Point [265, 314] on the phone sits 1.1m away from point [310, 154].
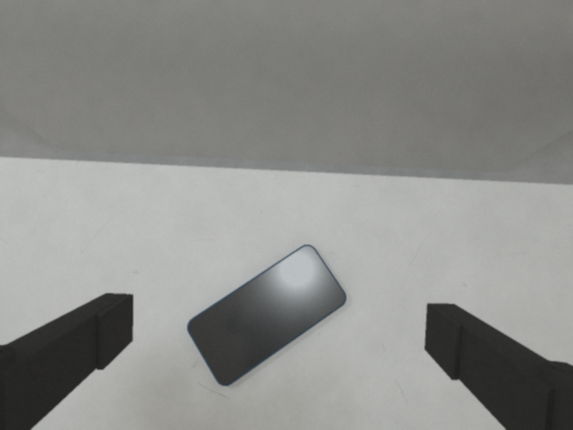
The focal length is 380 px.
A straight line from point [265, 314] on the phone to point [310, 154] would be 1.1m long.
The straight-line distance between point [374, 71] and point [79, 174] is 0.74m.
